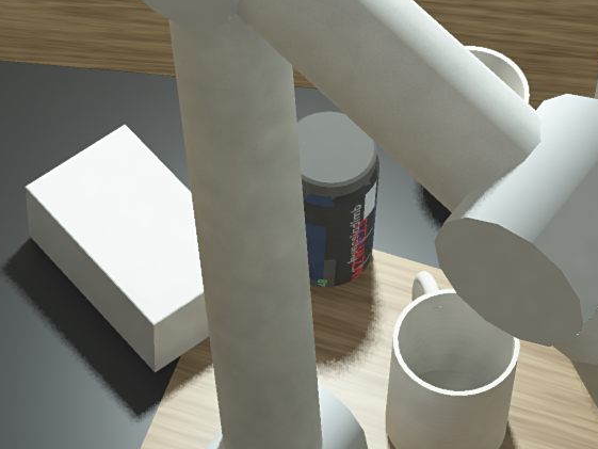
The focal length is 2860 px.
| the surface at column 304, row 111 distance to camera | 2 meters |
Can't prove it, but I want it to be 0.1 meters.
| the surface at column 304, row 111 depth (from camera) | 2 meters |
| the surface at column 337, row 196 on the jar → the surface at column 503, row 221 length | 0.6 meters |
